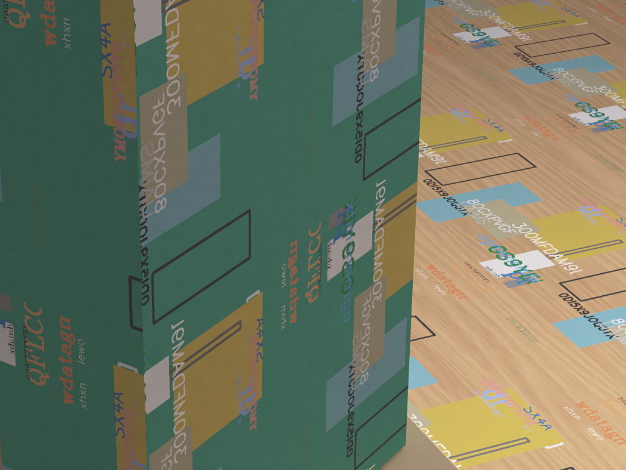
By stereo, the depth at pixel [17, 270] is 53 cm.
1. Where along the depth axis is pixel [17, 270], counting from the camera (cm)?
The camera is separated from pixel [17, 270] by 53 cm.
